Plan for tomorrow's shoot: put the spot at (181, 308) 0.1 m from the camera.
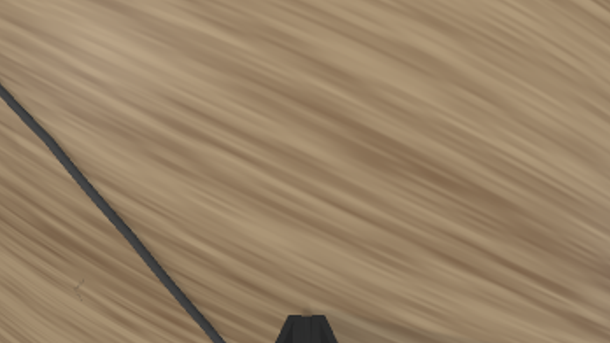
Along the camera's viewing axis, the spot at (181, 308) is 0.14 m out.
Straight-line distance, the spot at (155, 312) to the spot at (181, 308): 0.01 m.
